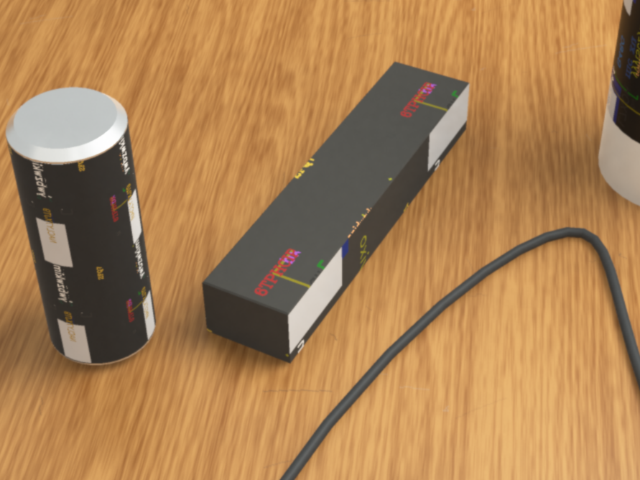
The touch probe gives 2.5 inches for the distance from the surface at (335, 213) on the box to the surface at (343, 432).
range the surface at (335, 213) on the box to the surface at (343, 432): 2.5 inches.
